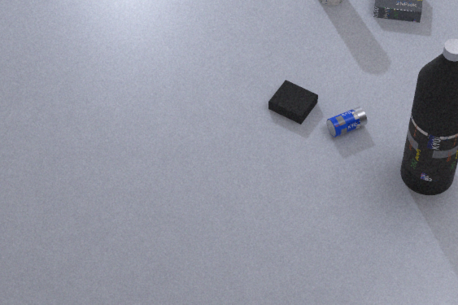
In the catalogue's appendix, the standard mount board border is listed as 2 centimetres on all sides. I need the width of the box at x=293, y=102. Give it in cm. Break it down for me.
Depth ≈ 189.3 cm
Opposite edges: (275, 93), (311, 110)
Span in pixels = √((311 - 275)² + (110 - 93)²) = 40 px
Focal length ≈ 1110 px
Physical span = depth × span in pixels / focal length = 189.3 × 40 / 1110 = 6.8 cm
